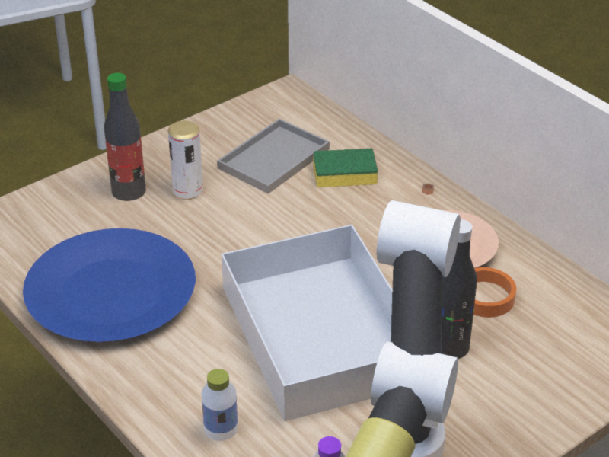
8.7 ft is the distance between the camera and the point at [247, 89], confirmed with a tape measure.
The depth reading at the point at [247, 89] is 8.7 ft.
